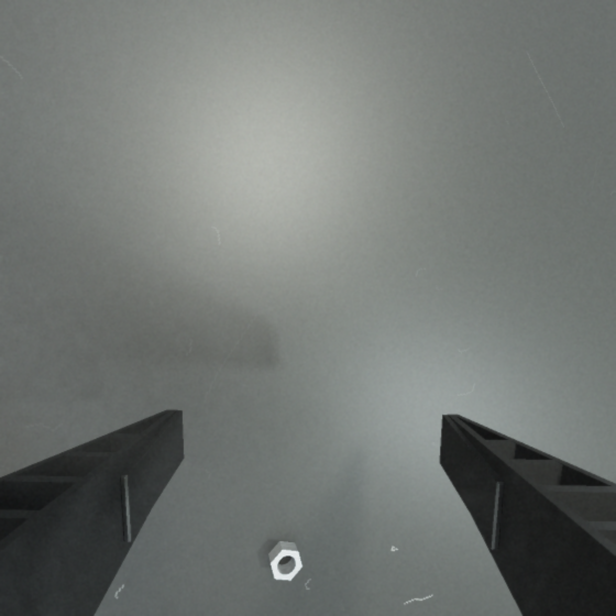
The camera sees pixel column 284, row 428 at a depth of 176 mm.
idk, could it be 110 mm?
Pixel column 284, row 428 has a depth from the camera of 176 mm.
